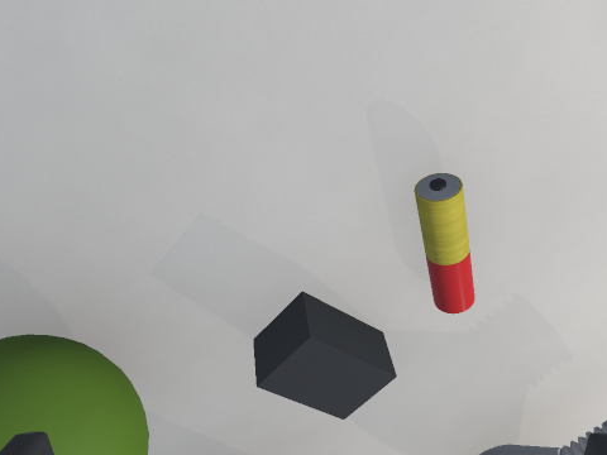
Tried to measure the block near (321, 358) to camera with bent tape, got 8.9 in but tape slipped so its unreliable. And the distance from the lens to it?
Approx. 7.4 in.

